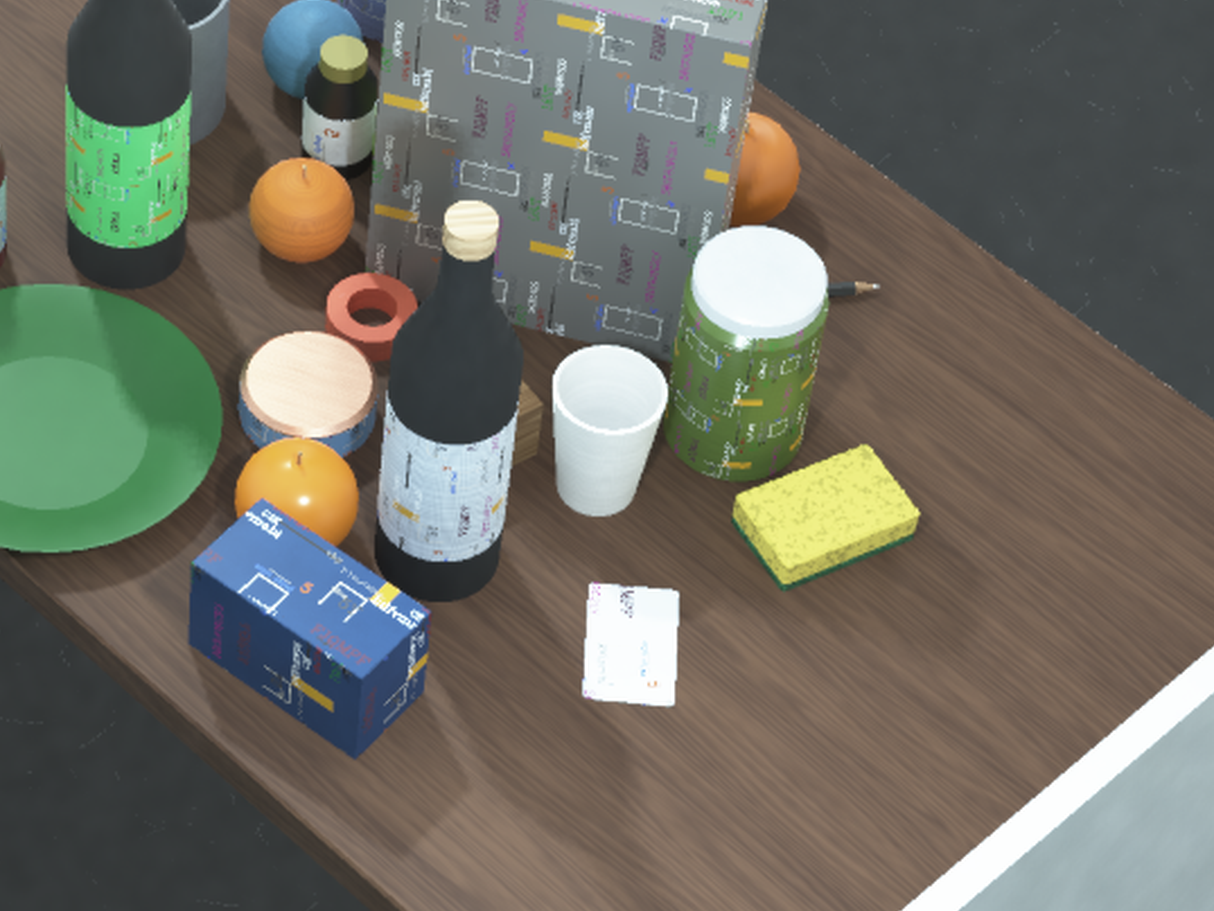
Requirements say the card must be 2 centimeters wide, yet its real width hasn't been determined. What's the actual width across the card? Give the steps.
Depth ≈ 269.7 cm
Endpoints: (588, 642), (676, 647)
Size in pixels = √((676 - 588)² + (647 - 642)²) = 88 px
Focal length ≈ 4530 px
Actual size = depth × size in pixels / focal length = 269.7 × 88 / 4530 = 5.2 cm
